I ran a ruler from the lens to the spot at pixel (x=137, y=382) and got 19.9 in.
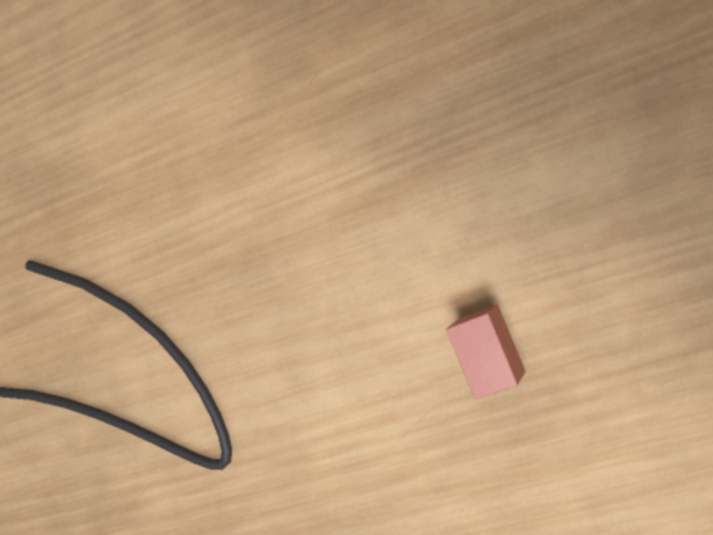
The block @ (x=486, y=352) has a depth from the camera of 15.9 in.
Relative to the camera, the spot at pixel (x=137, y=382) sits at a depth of 19.9 in.
